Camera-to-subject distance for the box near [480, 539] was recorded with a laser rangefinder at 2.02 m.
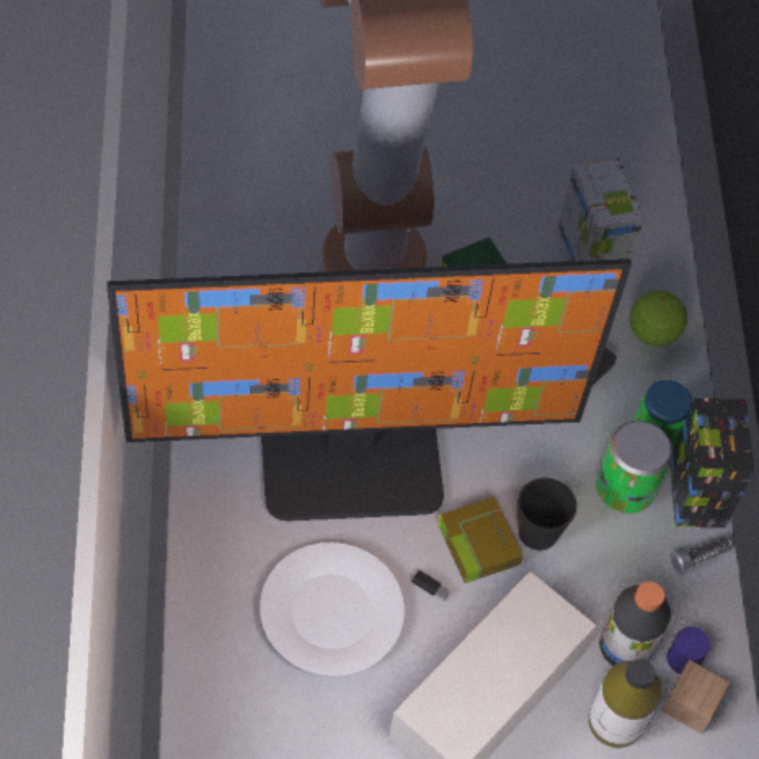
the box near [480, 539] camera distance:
2.02 m
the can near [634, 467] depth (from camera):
1.98 m
